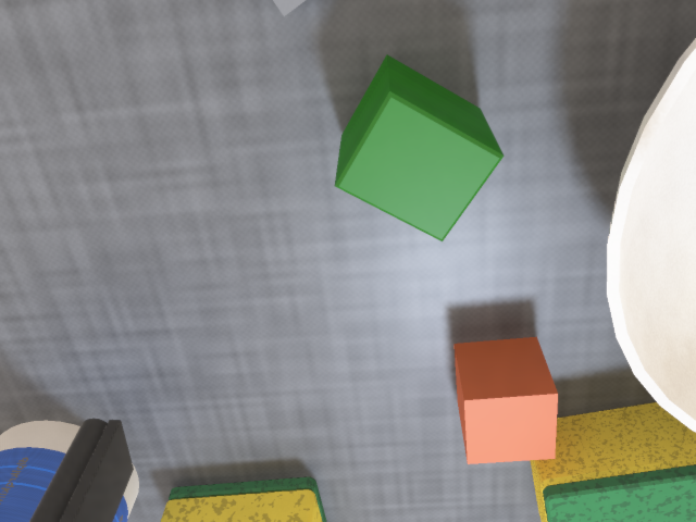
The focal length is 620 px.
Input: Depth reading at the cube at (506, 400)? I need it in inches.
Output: 8.2
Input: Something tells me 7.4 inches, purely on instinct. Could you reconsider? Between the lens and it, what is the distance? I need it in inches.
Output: 8.2
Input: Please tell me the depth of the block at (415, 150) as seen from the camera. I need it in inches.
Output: 6.1
